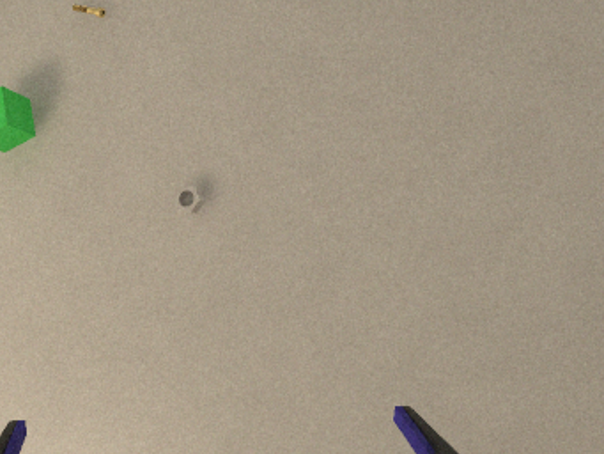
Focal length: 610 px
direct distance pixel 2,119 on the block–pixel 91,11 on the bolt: 13.1 cm
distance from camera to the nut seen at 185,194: 46.2 cm
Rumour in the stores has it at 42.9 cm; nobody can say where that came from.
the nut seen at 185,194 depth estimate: 46.2 cm
